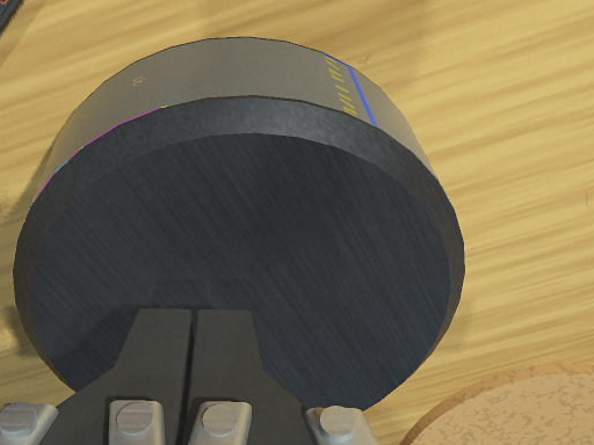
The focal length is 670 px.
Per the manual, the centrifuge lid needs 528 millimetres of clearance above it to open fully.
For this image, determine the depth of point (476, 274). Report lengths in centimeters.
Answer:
17.2
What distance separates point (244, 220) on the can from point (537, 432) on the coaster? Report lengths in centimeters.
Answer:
14.1
